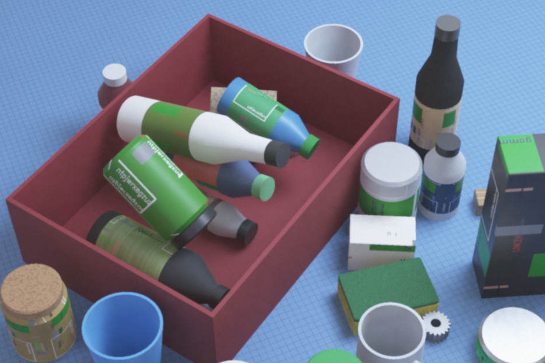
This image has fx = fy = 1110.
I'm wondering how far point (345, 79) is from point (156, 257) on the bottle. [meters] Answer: 0.35
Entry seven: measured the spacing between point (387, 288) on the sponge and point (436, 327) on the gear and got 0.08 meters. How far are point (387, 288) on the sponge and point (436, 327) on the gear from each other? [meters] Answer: 0.08
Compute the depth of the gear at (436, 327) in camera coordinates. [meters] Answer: 1.4
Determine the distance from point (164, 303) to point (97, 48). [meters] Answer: 0.59
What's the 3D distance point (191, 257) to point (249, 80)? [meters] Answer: 0.37
